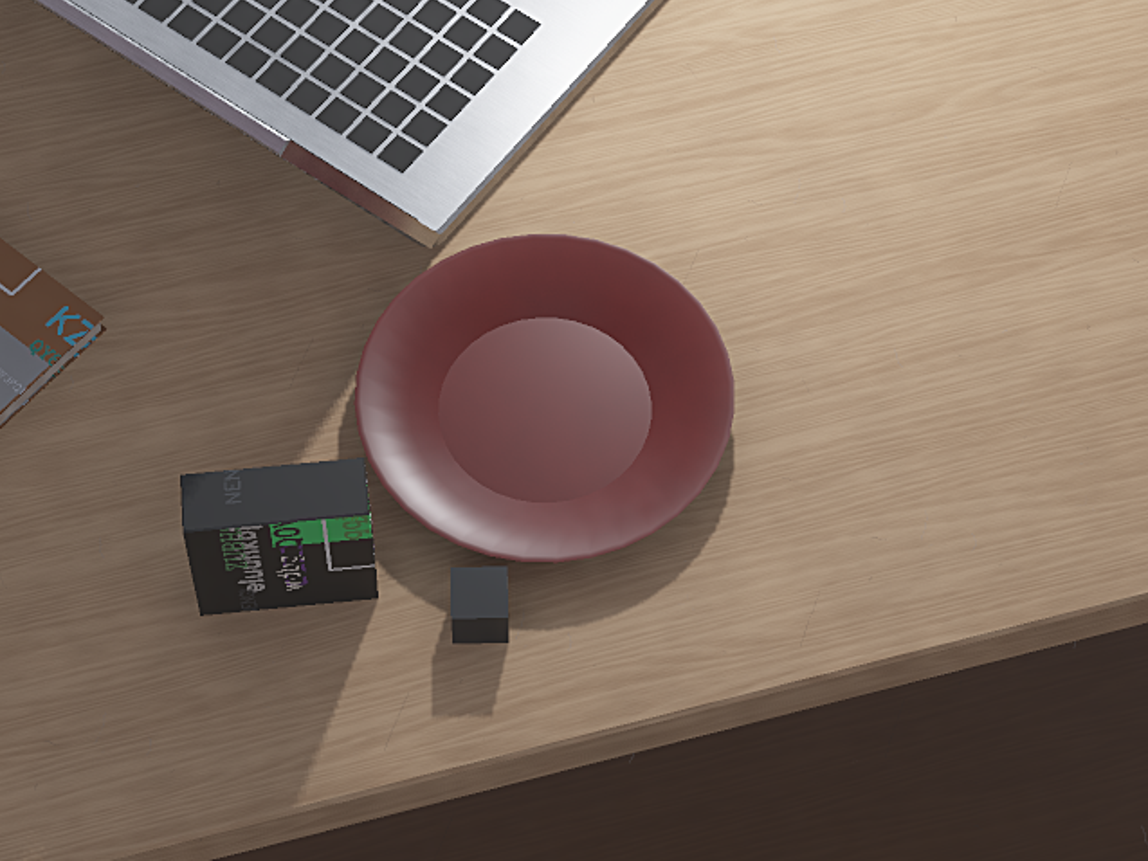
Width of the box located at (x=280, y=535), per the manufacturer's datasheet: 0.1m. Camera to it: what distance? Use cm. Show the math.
Real size ≈ 10.0 cm (from the question)
Opposite edges: (186, 545), (372, 527)
Size in the image = √((372 − 186)² + (545 − 527)²) = 187 px
Focal length ≈ 3220 px
Depth = focal length × real size / size in the image = 3220 × 10.0 / 187 = 172.2 cm
